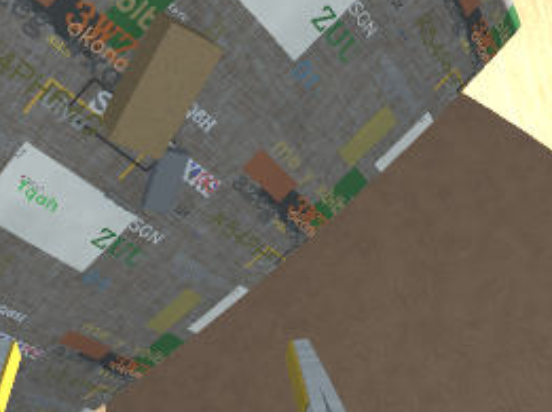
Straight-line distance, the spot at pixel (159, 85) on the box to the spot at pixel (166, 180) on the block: 0.103m.
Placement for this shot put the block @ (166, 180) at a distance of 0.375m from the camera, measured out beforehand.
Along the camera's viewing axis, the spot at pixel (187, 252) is 0.447m out.
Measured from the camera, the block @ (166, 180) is 0.375m away.
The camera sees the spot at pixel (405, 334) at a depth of 0.647m.
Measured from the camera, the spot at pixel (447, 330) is 0.613m away.
